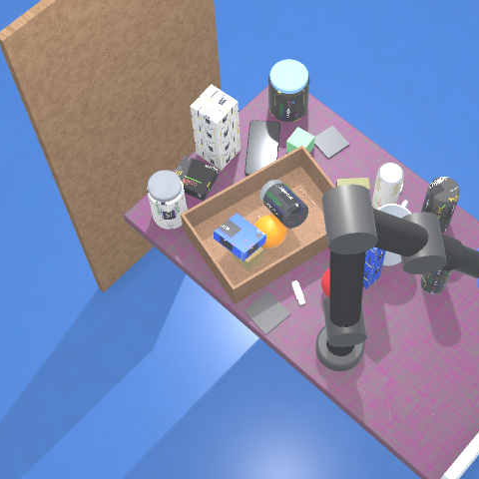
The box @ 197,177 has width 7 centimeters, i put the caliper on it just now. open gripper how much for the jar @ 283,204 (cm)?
5 centimeters
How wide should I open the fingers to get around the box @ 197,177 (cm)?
7 centimeters
